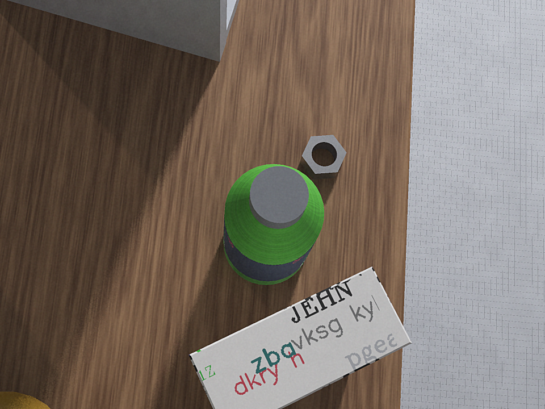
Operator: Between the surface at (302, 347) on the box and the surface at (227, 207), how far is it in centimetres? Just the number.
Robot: 12
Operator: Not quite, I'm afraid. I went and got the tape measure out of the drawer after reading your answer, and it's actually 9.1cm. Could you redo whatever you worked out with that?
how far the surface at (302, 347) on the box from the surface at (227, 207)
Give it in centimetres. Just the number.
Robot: 9.1
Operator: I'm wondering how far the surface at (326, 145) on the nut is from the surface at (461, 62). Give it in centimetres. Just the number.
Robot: 79
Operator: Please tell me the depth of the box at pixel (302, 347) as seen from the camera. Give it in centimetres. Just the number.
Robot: 26.6
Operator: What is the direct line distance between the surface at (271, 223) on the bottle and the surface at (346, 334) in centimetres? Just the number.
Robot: 6.4
